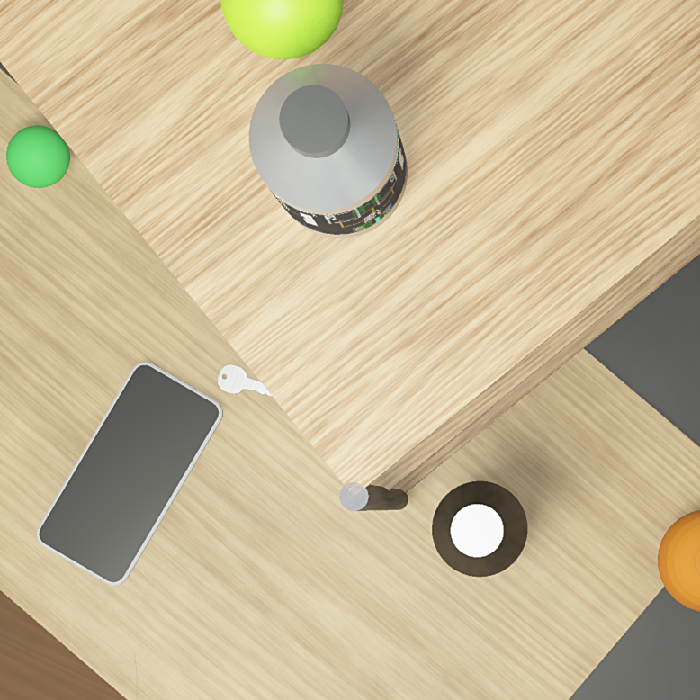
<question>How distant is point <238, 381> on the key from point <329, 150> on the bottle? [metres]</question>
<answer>0.538</answer>
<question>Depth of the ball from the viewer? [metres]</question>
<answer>1.369</answer>
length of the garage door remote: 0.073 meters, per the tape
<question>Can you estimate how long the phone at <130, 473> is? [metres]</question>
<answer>0.144</answer>
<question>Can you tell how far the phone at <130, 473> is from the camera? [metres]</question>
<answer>1.393</answer>
